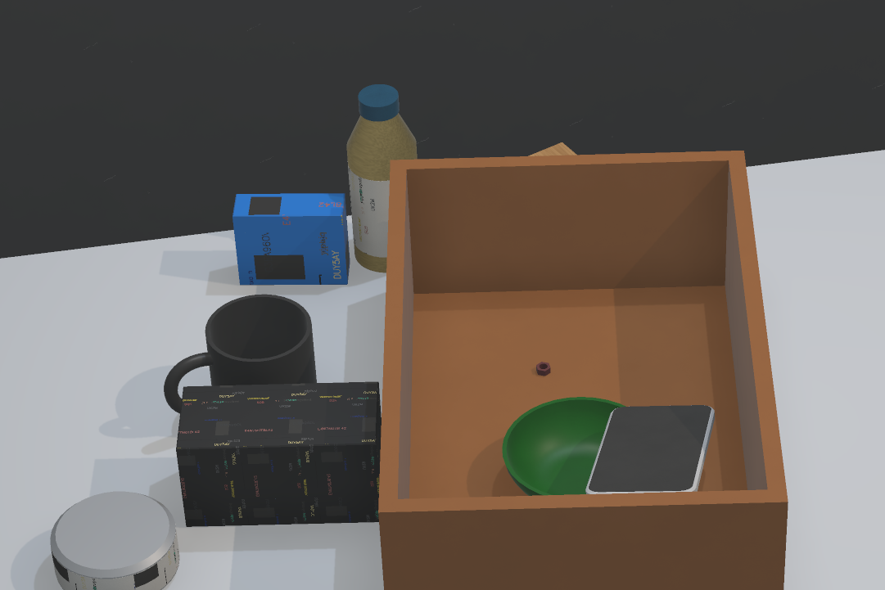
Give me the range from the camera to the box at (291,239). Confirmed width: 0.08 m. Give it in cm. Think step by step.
Physical span ~ 8.0 cm (as stated)
Opposite edges: (235, 239), (347, 238)
Span in the image = sqrt((347 - 235)**2 + (239 - 238)**2) = 112 px
Focal length ~ 2890 px
Depth = focal length * physical span / span in the image = 2890 * 8.0 / 112 = 206.4 cm
